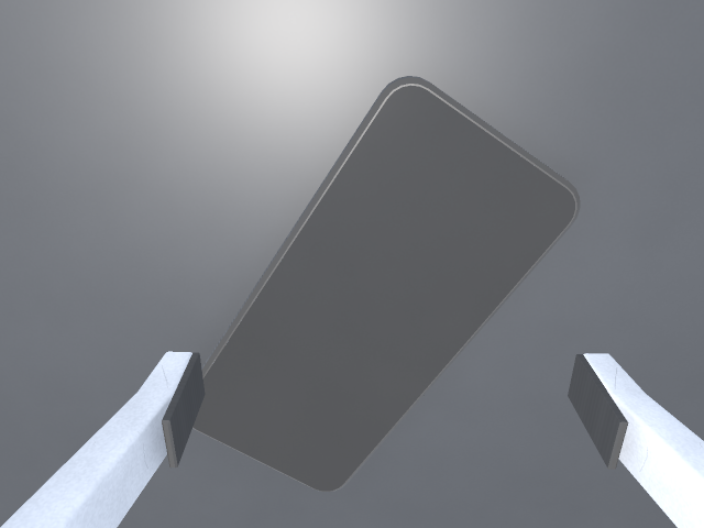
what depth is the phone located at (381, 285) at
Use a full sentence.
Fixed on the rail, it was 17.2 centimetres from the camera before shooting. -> The depth of the phone located at (381, 285) is 17.2 centimetres.
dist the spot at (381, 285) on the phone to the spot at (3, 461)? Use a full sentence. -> The spot at (381, 285) on the phone and the spot at (3, 461) are 16.5 centimetres apart.
